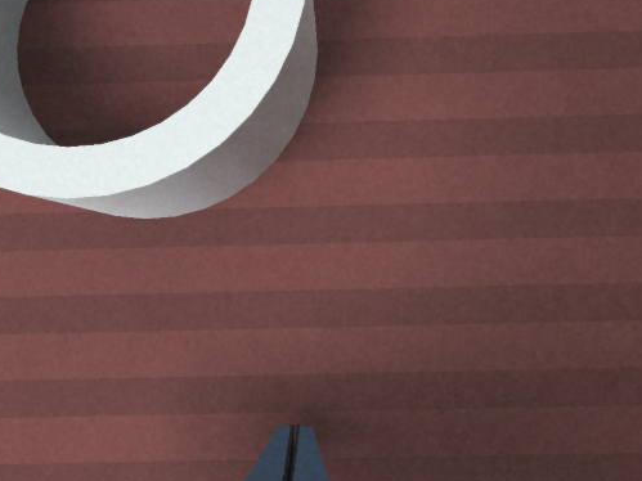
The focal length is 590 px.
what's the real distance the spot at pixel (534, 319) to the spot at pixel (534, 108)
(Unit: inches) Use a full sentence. Measured in 3D, the distance from the spot at pixel (534, 319) to the spot at pixel (534, 108) is 2 inches.
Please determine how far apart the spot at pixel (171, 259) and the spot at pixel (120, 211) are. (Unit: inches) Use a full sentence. The straight-line distance between the spot at pixel (171, 259) and the spot at pixel (120, 211) is 1 inch.
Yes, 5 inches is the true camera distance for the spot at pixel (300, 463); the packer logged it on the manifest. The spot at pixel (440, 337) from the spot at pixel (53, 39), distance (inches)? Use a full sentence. Going straight from the spot at pixel (440, 337) to the spot at pixel (53, 39) covers 5 inches.
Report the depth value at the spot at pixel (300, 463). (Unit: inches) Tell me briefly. The depth of the spot at pixel (300, 463) is 5 inches.
